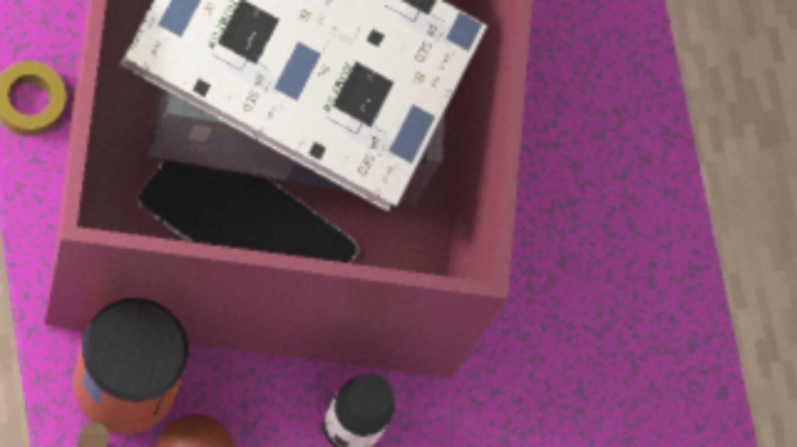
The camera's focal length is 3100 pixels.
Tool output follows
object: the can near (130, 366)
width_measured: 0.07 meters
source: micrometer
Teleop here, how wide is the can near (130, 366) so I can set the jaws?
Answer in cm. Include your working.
Real span ≈ 7.0 cm (as stated)
There's nothing to calculate: the width is 7.0 cm.
